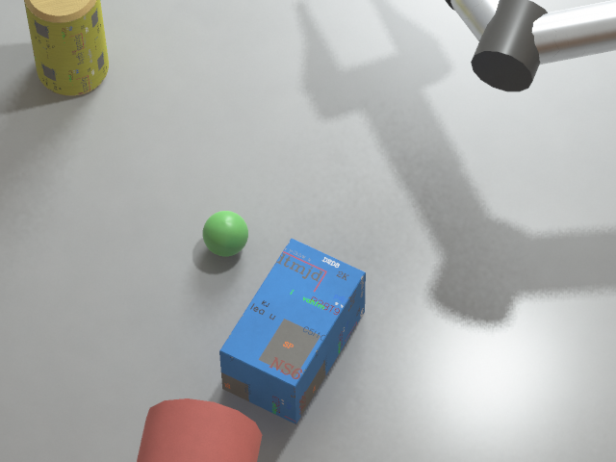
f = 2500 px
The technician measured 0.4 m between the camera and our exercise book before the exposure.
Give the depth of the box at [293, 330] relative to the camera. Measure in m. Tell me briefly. Approximately 2.1 m.
